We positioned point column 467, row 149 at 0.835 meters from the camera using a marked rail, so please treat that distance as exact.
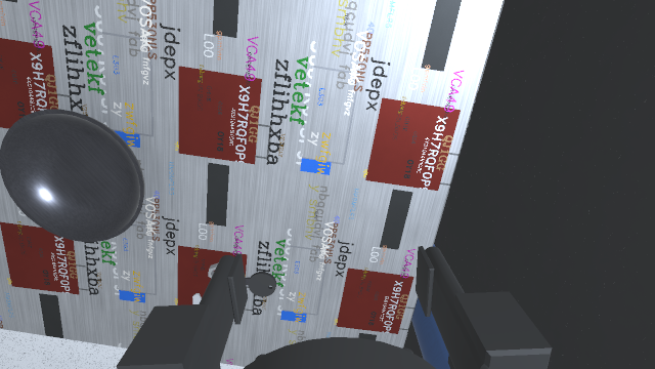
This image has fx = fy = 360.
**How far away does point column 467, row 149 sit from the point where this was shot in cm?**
That's 83.5 centimetres.

